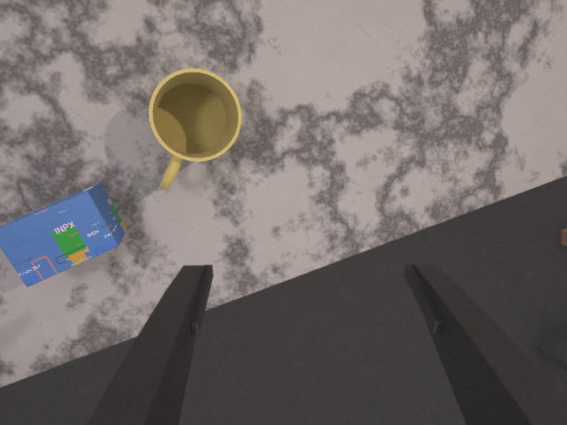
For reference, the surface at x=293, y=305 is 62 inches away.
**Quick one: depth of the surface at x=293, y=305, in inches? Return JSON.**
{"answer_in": 62}

